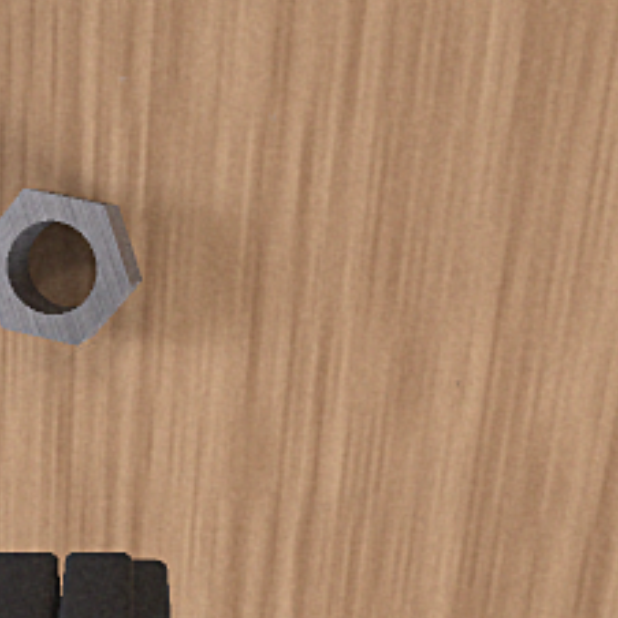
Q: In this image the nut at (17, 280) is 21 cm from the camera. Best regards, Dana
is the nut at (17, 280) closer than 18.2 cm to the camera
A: nope
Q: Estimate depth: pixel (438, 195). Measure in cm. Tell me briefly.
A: In camera coordinates, pixel (438, 195) has a depth of 22.2 cm.
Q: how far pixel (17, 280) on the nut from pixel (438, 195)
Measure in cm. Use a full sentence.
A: A string stretched from pixel (17, 280) on the nut to pixel (438, 195) would measure 10.4 cm.
